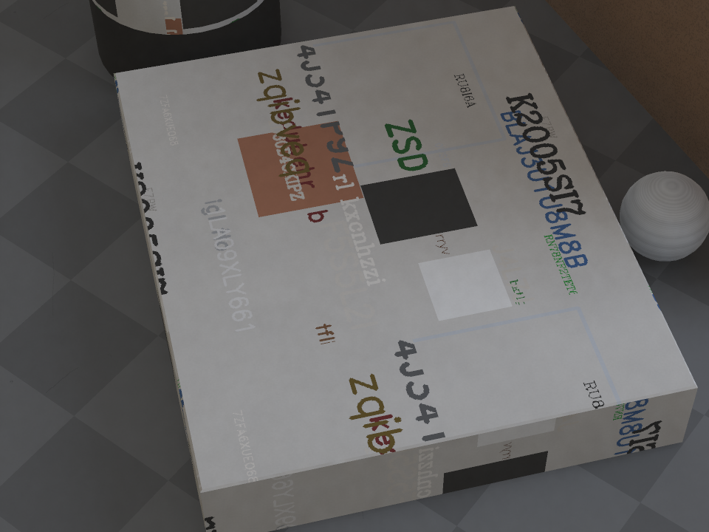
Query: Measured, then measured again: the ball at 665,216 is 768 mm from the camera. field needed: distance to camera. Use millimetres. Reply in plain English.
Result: I'll go with the given 768 mm.
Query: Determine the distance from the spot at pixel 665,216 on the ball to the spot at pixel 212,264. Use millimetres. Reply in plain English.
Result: It comes to 231 mm.
